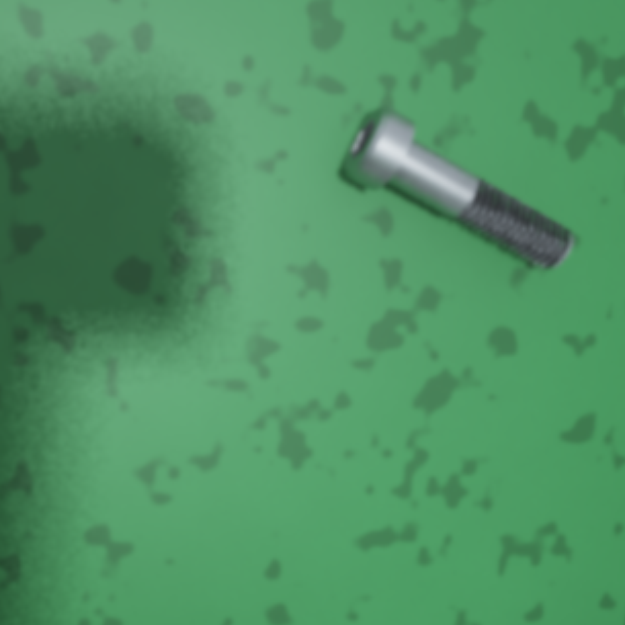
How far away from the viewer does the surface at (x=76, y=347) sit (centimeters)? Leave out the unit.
10.3
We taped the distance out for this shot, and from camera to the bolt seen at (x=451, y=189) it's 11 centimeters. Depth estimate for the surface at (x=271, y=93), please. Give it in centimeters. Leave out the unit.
11
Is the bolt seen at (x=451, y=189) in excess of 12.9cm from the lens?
No
